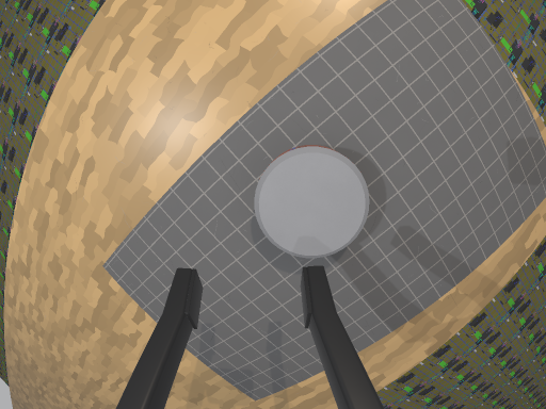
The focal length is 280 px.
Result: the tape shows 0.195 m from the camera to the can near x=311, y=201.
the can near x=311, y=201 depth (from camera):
0.195 m
